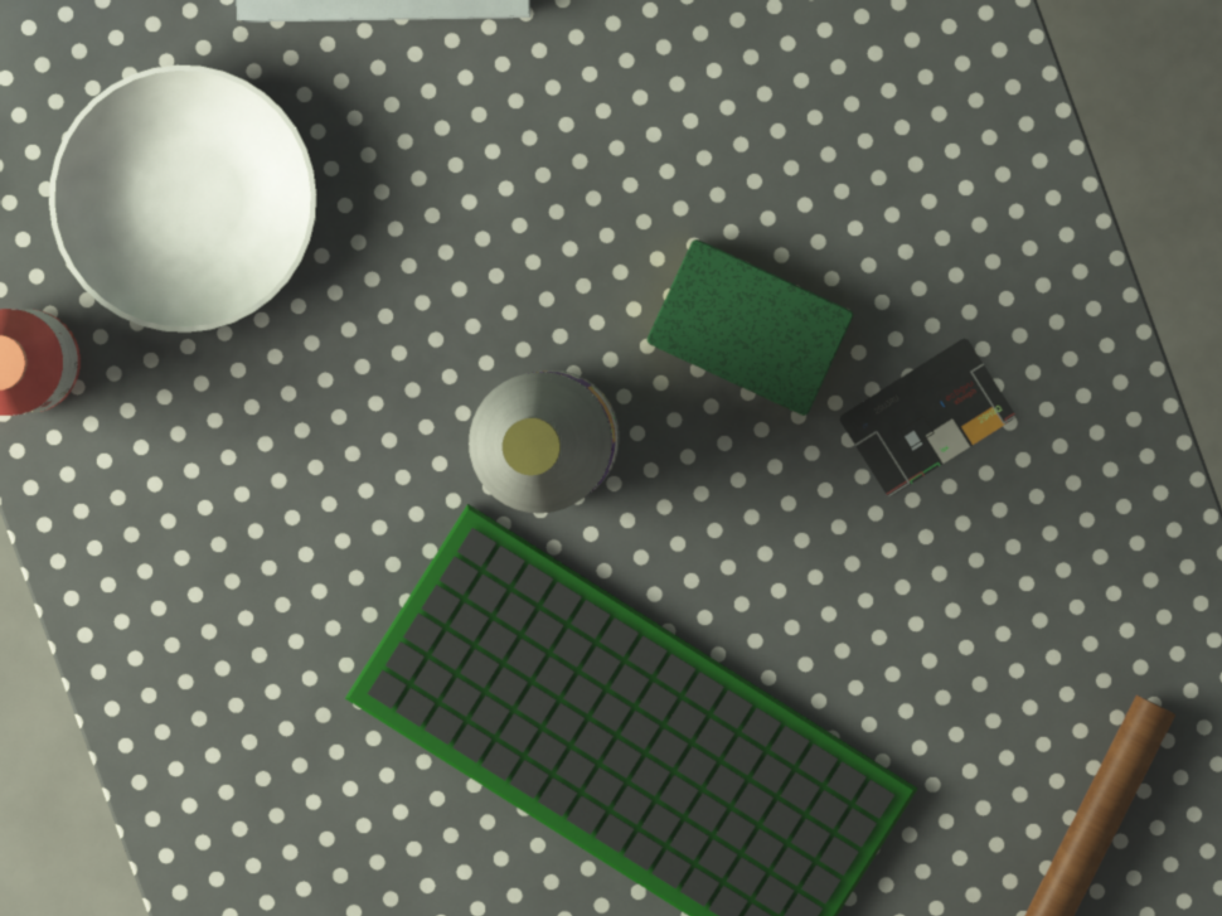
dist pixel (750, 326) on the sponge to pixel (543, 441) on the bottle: 0.3 m.
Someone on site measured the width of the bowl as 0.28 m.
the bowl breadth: 0.28 m.
